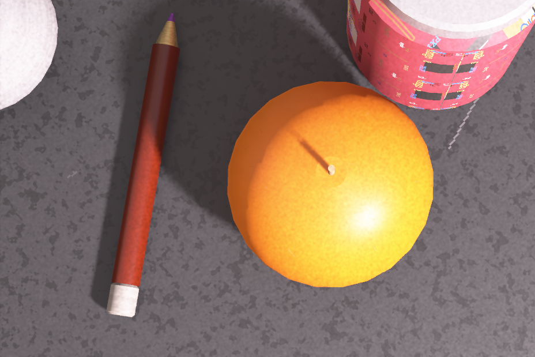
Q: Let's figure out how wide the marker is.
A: 1.1 centimeters
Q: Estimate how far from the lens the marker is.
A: 64.9 centimeters
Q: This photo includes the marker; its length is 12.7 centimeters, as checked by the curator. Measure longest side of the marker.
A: 12.7 centimeters
